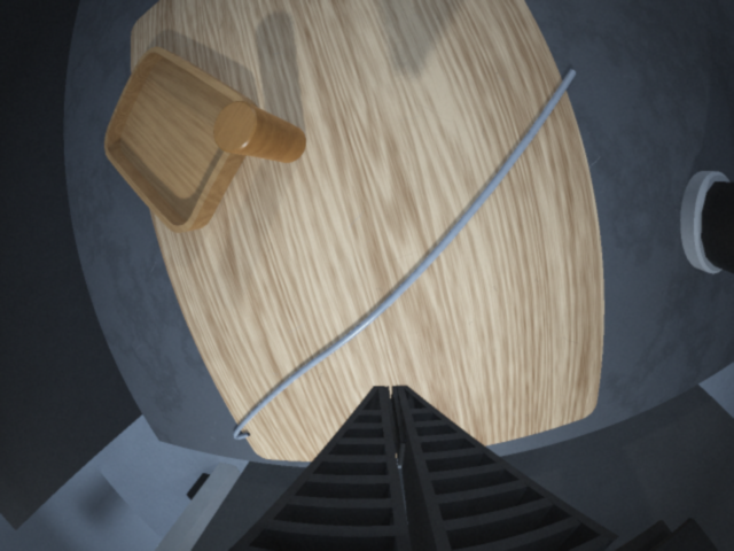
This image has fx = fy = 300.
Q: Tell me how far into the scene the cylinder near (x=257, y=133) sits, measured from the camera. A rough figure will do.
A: ~0.13 meters
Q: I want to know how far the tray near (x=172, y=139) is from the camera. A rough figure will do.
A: ~0.2 meters
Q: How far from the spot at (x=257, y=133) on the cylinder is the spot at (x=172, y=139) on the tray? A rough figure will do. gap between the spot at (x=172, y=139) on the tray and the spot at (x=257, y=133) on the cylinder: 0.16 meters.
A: 0.16 meters
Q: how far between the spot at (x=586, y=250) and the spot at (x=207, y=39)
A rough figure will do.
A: ~0.39 meters
